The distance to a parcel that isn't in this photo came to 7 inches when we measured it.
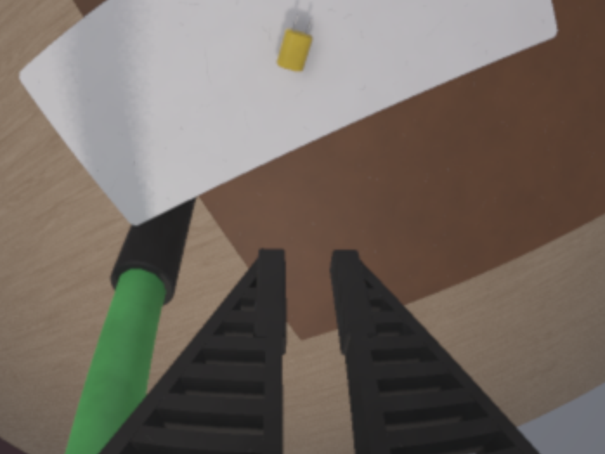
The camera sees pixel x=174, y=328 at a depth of 76 inches.
